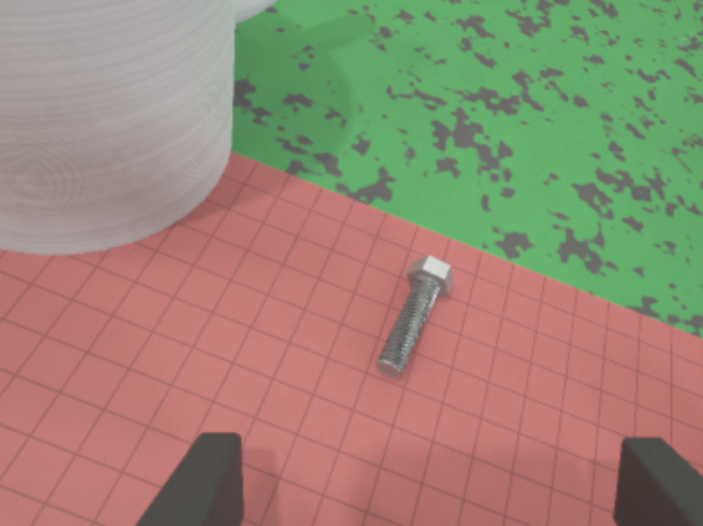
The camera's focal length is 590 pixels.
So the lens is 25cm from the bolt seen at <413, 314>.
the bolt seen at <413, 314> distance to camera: 25cm
